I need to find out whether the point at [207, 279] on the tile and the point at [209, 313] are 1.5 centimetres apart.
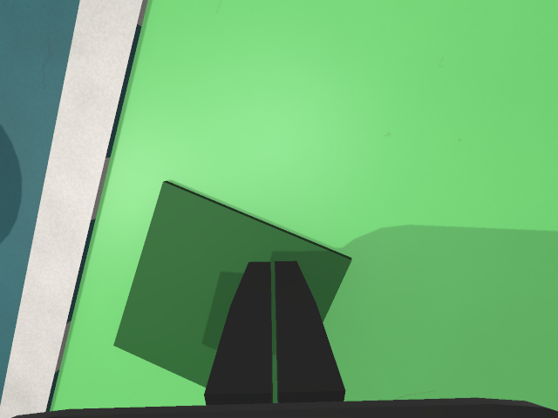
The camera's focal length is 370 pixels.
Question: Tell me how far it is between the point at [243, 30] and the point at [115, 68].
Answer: 3.8 centimetres

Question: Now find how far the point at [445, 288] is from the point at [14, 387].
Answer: 15.1 centimetres

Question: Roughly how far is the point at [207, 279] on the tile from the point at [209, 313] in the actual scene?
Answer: 1.1 centimetres

